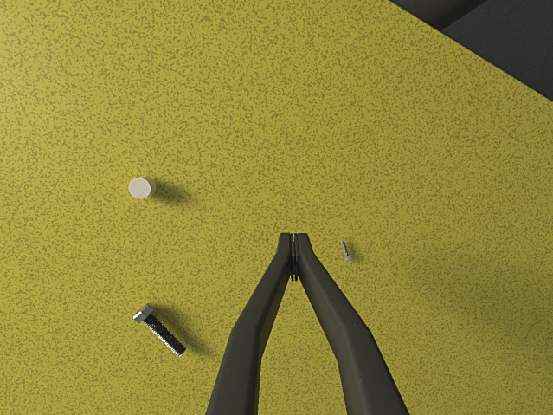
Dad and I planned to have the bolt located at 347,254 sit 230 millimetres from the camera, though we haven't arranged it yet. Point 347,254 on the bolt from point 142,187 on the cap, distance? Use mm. 189 millimetres
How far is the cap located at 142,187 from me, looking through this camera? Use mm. 219 millimetres
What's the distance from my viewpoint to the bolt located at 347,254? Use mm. 255 millimetres
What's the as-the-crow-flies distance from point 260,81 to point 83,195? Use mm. 178 millimetres
